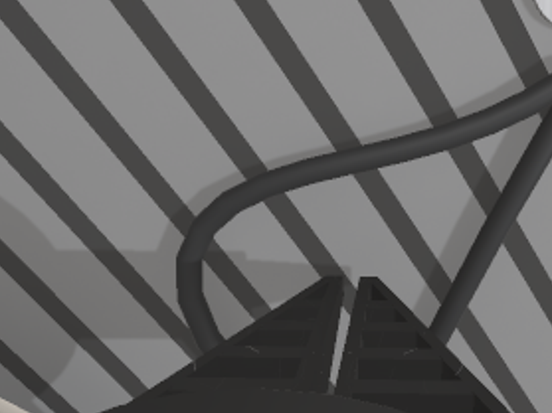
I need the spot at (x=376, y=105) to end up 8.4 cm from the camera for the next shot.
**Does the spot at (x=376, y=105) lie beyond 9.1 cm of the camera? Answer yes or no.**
Yes

